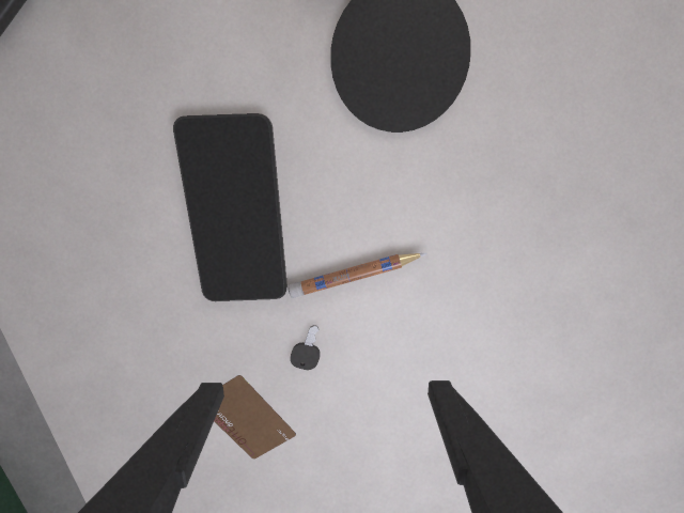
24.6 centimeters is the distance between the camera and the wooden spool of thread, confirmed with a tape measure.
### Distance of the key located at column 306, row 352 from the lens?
32.1 centimeters.

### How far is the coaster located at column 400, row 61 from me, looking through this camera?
24.6 centimeters.

